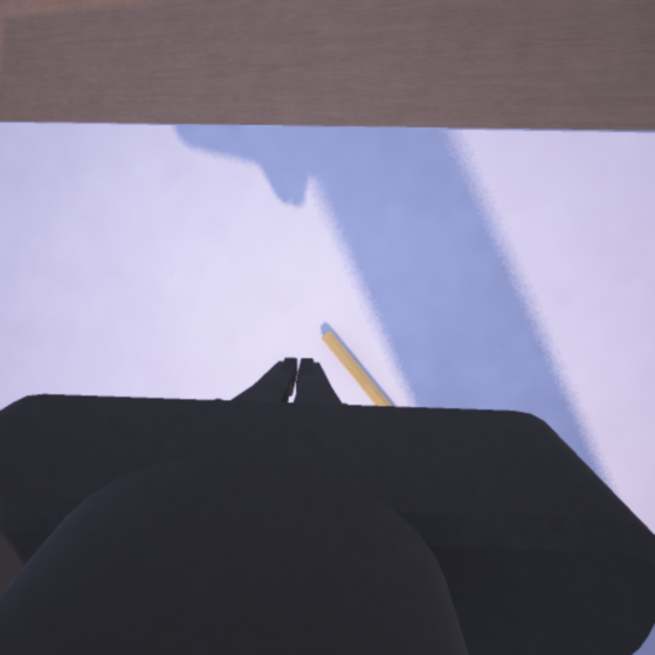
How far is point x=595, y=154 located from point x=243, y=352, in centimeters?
Approx. 26 centimetres
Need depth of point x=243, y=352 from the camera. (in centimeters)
Approx. 28 centimetres
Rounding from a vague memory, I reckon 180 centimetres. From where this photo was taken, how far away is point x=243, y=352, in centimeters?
Approx. 28 centimetres
